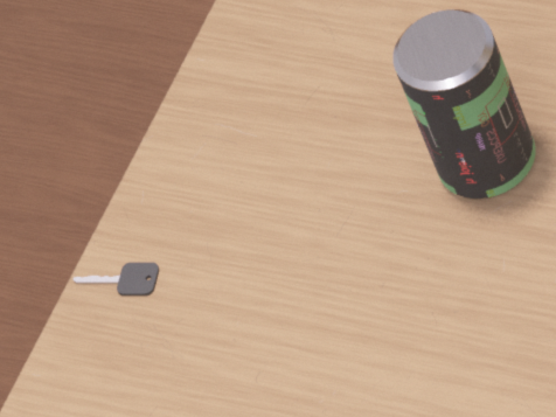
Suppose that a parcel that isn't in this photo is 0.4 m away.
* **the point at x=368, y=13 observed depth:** 3.7 m.
